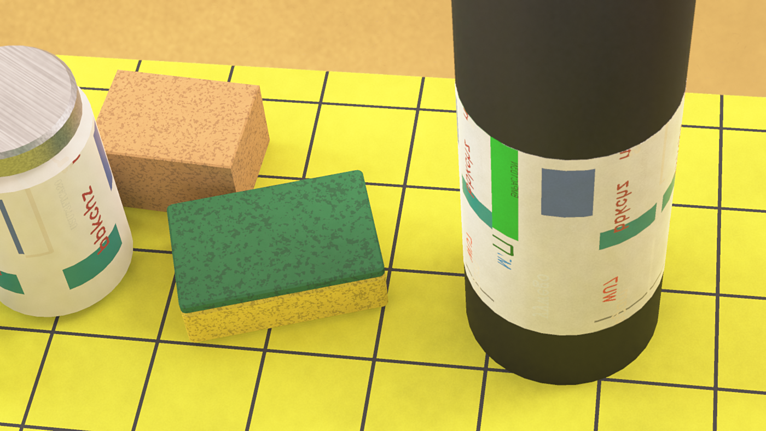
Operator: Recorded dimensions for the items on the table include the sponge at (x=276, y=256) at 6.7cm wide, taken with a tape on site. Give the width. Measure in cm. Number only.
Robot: 6.7
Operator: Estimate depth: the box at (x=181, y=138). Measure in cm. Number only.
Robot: 76.6
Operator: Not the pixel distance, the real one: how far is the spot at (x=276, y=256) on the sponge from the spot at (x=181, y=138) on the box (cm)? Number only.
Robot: 8.1
